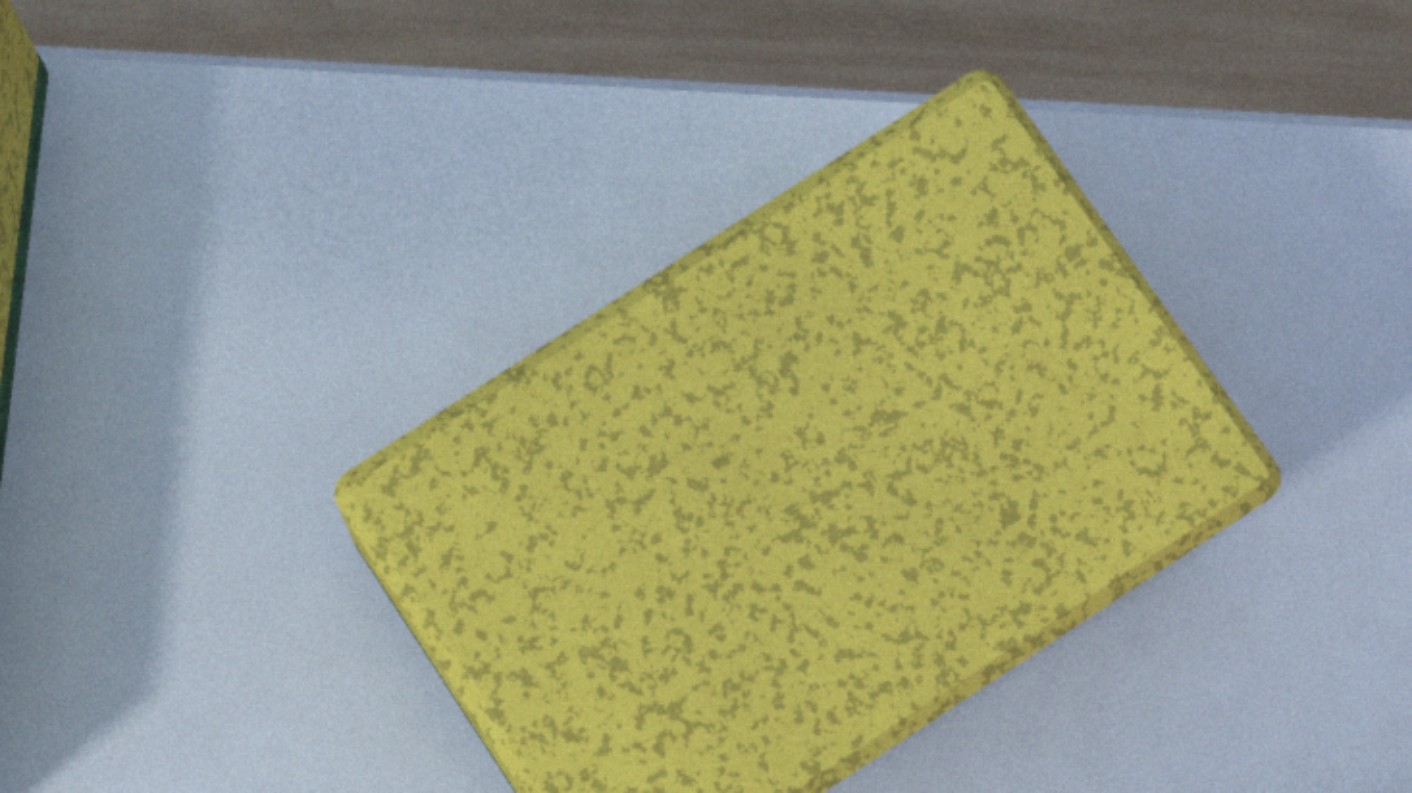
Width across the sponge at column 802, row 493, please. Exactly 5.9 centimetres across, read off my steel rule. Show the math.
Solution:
Actual size = 5.9 cm (your figure)
Answer: 5.9 cm
